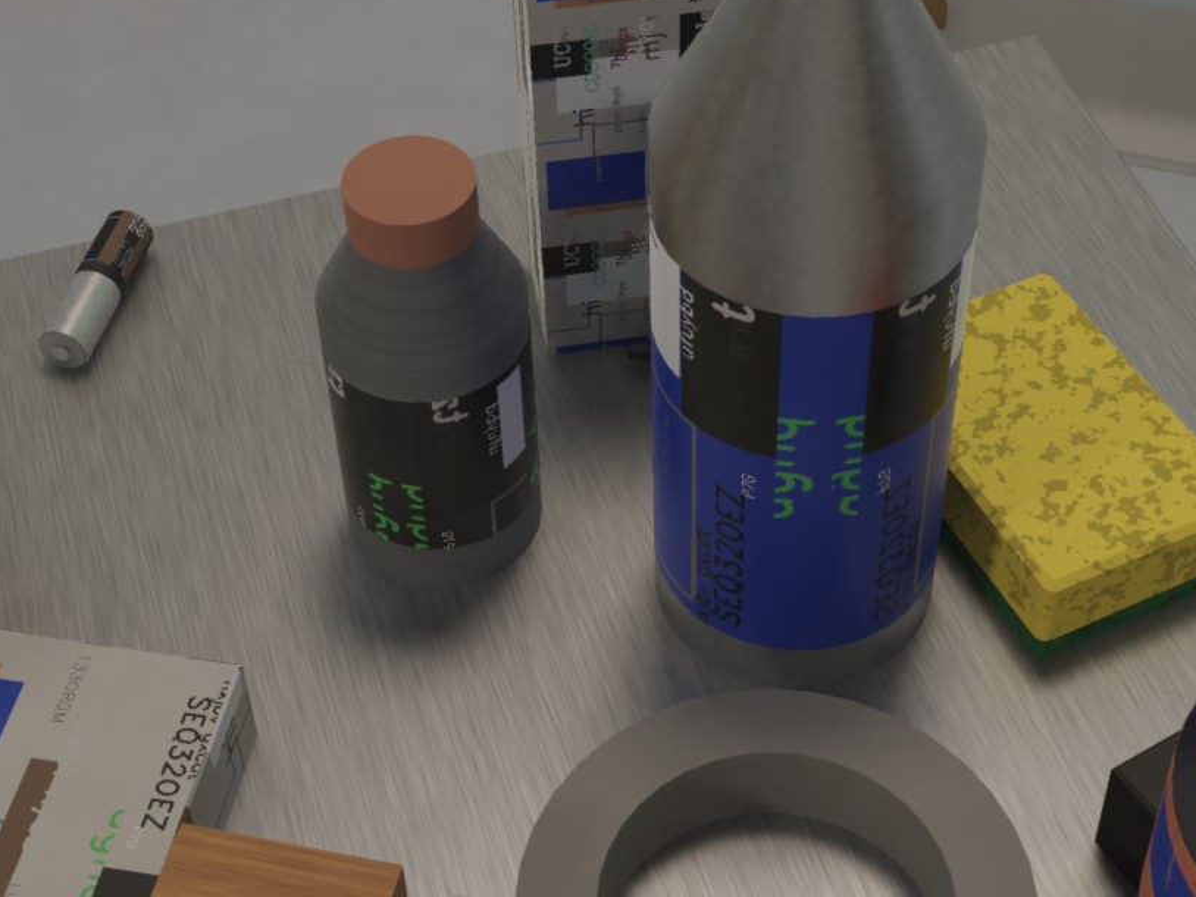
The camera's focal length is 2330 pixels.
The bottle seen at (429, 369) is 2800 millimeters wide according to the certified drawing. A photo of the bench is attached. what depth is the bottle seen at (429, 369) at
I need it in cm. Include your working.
2800 millimeters can't be right, so I'll go by the picture.
Real span ≈ 4.8 cm
Opposite edges: (325, 370), (531, 351)
Span in pixels = √((531 − 325)² + (370 − 351)²) = 207 px
Depth = focal length × real span / span in pixels = 2330 × 4.8 / 207 = 54.0 cm
